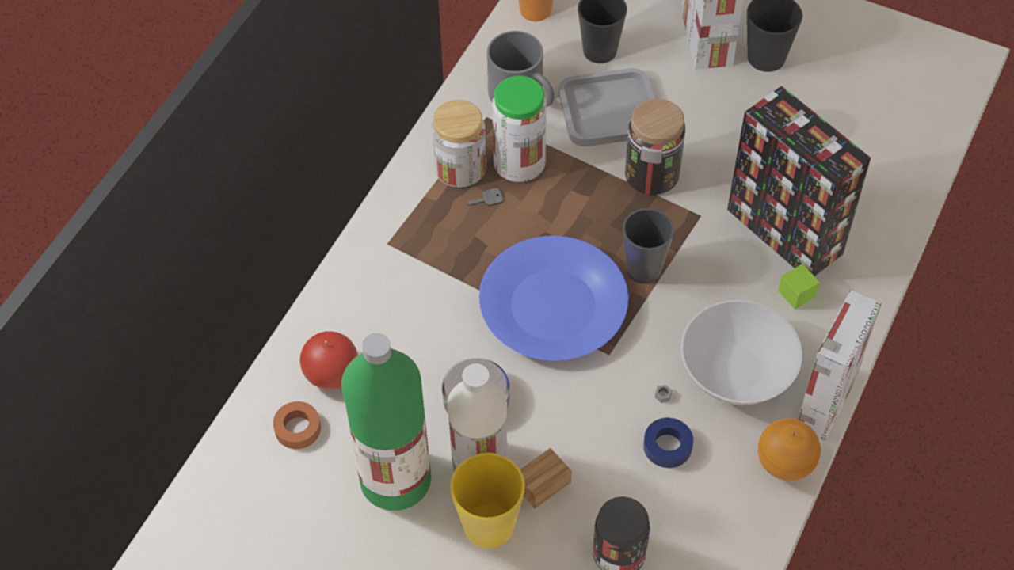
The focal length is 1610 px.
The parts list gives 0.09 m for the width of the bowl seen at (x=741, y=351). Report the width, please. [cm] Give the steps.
True size = 9.0 cm (as stated)
No estimate is needed, so the answer is 9.0 cm.
